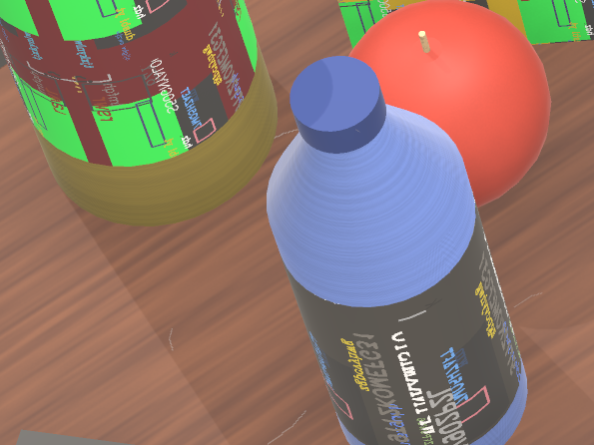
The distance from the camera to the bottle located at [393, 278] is 1.89 metres.
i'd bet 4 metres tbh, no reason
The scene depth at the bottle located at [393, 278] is 1.89 metres.
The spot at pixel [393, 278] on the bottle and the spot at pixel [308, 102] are 0.07 metres apart.
